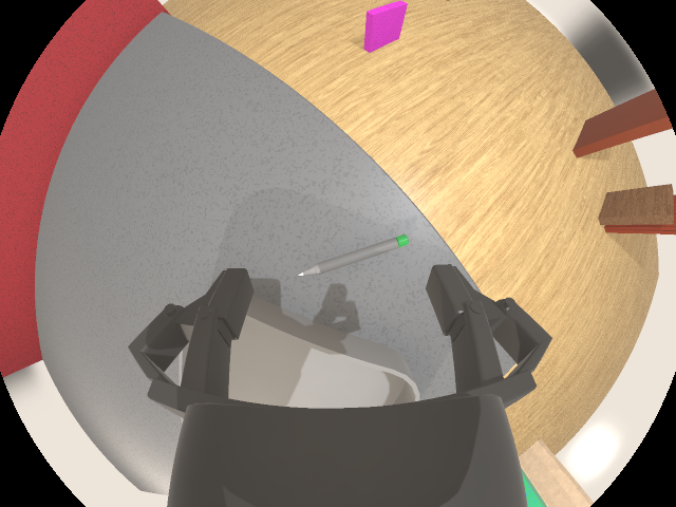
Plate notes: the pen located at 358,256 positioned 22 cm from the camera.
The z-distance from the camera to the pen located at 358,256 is 22 cm.
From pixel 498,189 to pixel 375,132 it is 95.3 cm.
